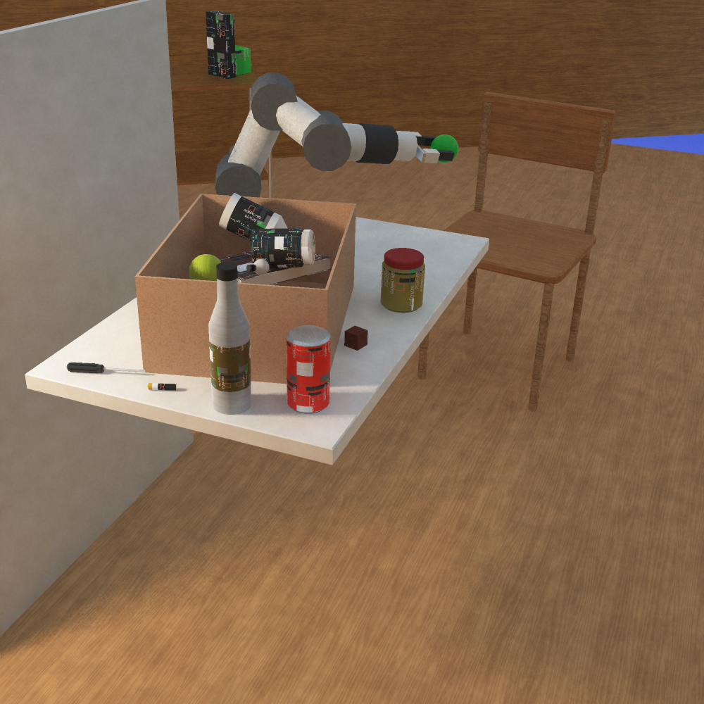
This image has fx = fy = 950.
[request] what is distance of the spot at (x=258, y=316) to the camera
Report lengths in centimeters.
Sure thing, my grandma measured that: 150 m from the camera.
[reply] 150 m can't be right. It looks like about 147 centimeters.
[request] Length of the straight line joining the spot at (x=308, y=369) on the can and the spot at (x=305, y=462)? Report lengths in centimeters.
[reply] approximately 129 centimeters
